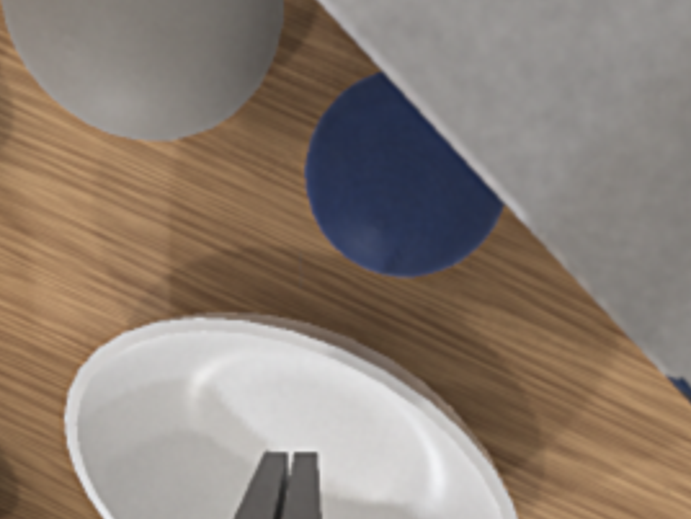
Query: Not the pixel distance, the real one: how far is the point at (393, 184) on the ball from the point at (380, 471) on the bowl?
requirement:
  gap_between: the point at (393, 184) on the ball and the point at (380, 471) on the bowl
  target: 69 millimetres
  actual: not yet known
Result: 94 millimetres
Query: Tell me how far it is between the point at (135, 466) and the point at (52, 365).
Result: 37 millimetres
